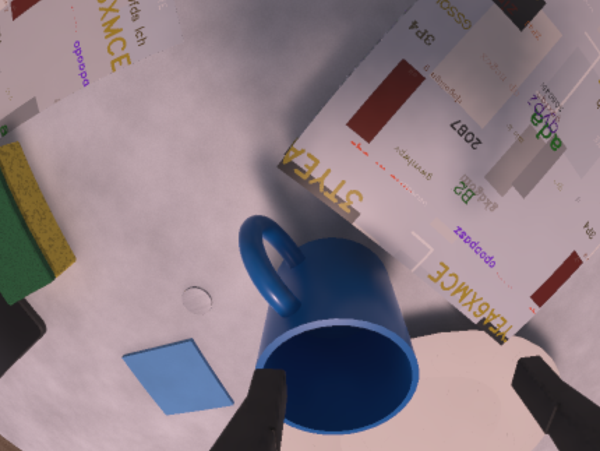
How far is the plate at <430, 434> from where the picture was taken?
25.2 cm
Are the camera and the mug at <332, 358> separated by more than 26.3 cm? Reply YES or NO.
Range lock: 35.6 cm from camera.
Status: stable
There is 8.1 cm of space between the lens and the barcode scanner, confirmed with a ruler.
YES
